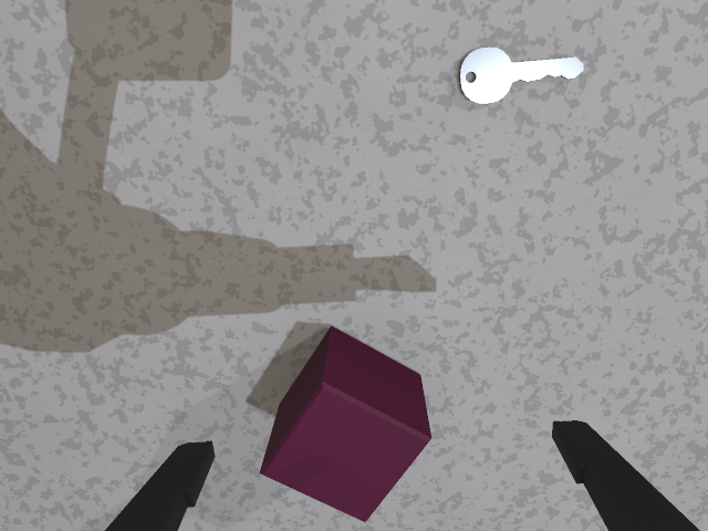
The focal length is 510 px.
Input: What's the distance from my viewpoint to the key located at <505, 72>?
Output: Relative to the camera, the key located at <505, 72> sits at a depth of 18.7 cm.
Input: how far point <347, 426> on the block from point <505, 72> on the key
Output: The segment joining point <347, 426> on the block and point <505, 72> on the key has a length of 14.5 cm.
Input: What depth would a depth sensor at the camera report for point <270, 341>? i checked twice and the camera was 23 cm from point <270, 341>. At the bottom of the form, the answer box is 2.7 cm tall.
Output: The z-distance from the camera to point <270, 341> is 23 cm.
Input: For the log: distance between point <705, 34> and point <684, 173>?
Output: A straight line from point <705, 34> to point <684, 173> would be 5.2 cm long.
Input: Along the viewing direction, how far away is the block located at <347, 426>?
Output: The distance from the camera to the block located at <347, 426> is 18.7 cm.
